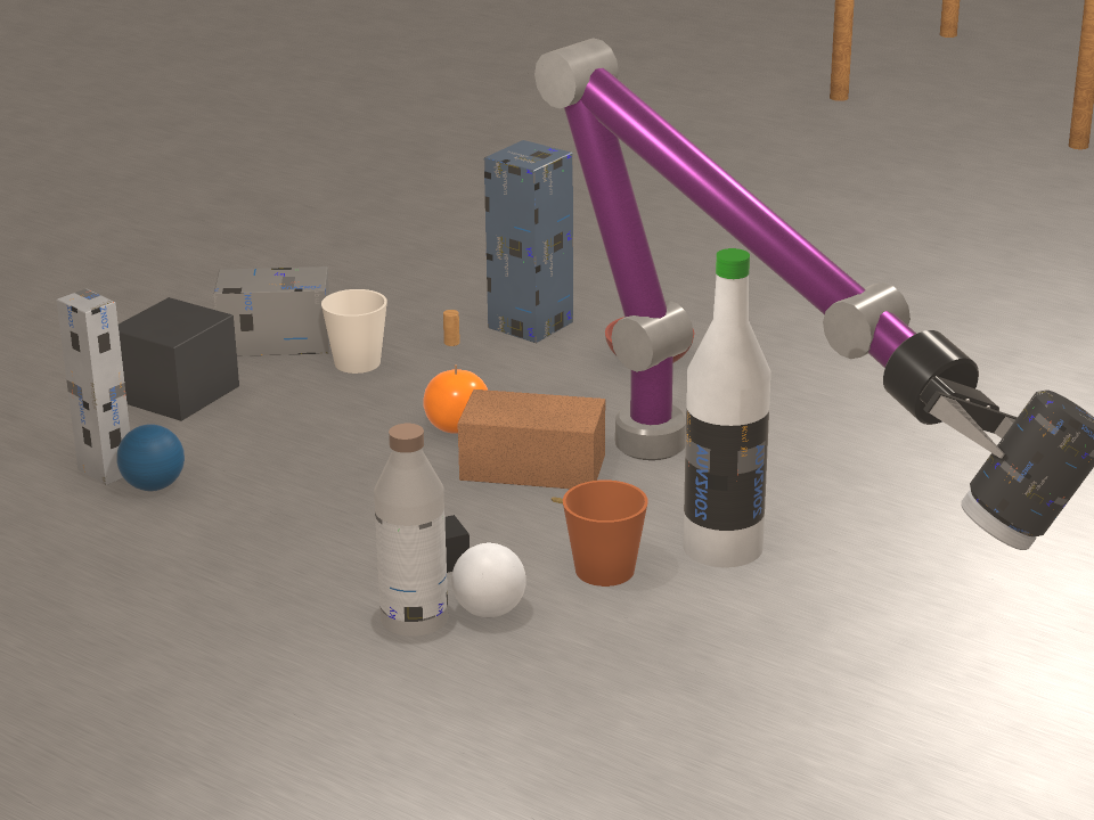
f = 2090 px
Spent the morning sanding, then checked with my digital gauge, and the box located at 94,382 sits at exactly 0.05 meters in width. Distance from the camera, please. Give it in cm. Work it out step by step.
Real size = 5.0 cm (your figure)
Edge pixels: (68, 390), (123, 383)
Size in pixels = sqrt((123 - 68)**2 + (390 - 383)**2) = 55 px
Distance from the camera = focal length * real size / size in pixels = 2090 * 5.0 / 55 = 190.0 cm
